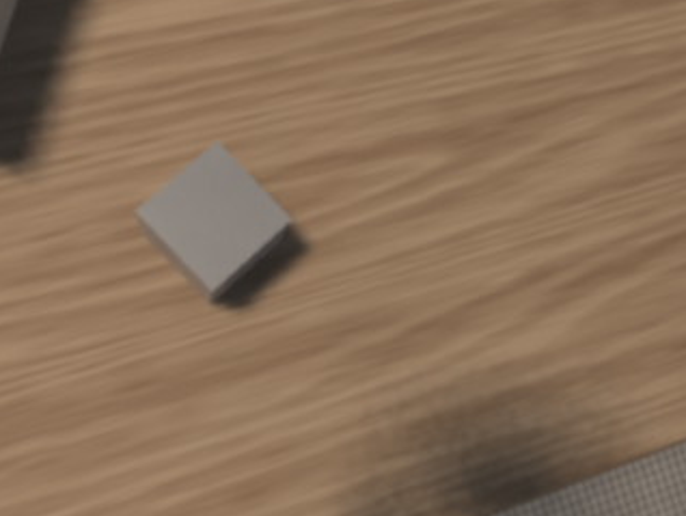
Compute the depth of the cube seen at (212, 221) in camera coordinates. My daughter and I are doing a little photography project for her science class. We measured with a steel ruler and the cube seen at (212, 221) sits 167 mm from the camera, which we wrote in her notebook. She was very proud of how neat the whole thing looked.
167 mm
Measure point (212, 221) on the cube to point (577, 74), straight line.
around 109 mm
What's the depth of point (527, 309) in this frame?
around 201 mm
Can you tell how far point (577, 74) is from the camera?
around 215 mm
